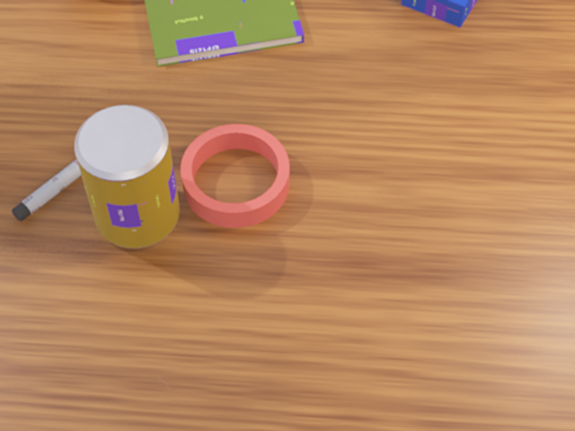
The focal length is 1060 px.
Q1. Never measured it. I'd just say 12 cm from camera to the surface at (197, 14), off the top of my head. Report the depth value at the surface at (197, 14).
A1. The z-distance from the camera to the surface at (197, 14) is 104.3 cm.

